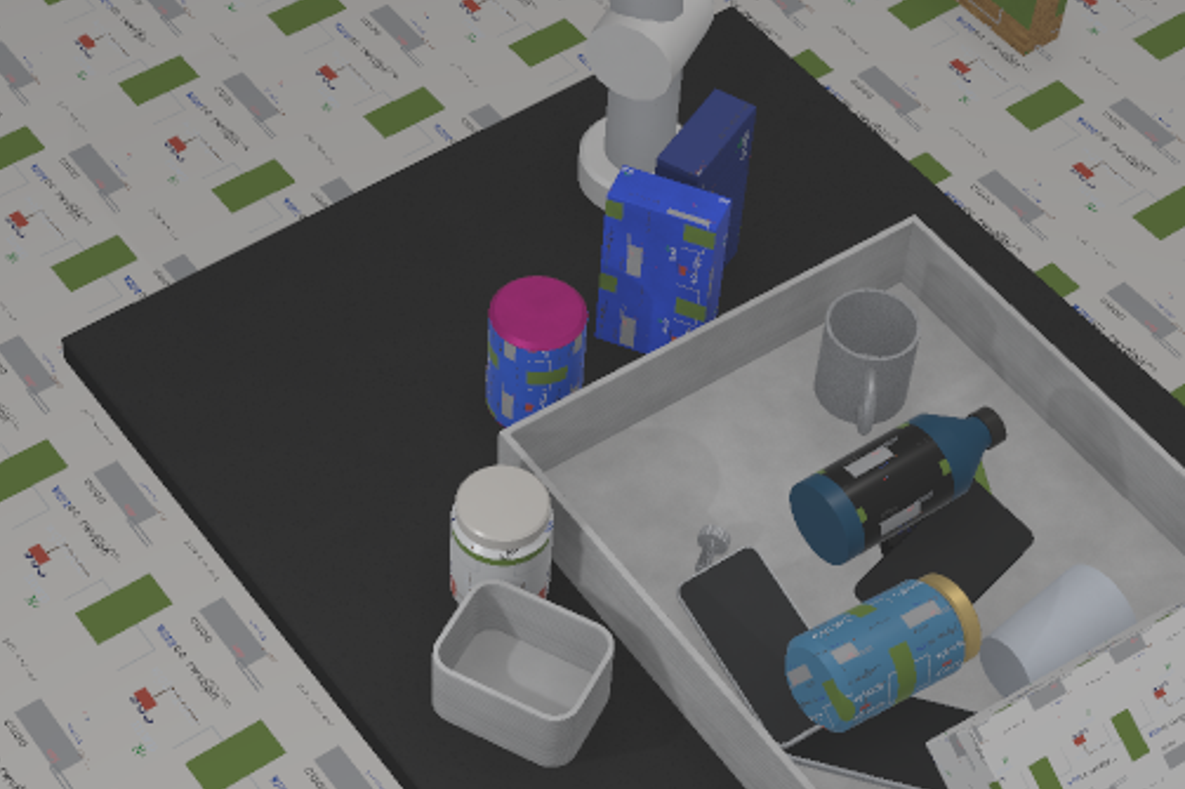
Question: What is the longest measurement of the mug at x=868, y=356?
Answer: Around 0.1 metres long.

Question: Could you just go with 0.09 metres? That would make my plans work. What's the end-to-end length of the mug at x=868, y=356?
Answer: 0.1 metres end to end.

